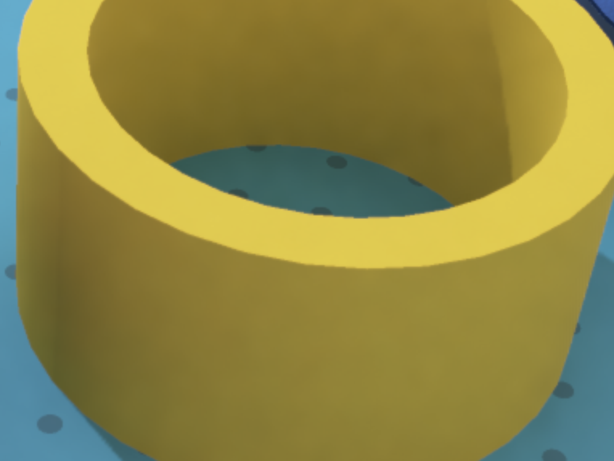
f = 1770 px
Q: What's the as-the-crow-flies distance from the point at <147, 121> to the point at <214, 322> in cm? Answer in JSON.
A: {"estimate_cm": 7.5}
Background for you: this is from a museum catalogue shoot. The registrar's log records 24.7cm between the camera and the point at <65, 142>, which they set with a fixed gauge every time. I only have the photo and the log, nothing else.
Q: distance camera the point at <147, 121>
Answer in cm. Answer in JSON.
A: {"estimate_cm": 30.7}
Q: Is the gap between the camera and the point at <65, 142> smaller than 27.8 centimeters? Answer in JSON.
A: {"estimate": true}
